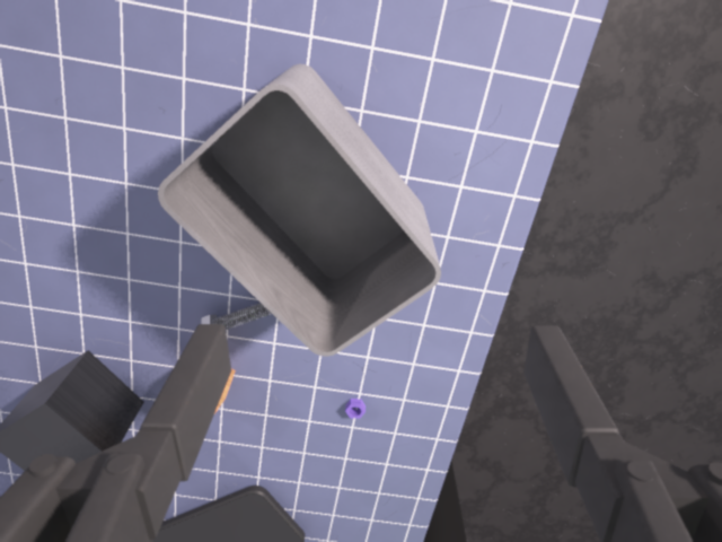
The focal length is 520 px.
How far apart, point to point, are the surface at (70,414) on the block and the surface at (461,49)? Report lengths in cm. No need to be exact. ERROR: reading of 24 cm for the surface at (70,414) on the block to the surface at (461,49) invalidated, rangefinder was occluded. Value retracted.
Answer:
32 cm
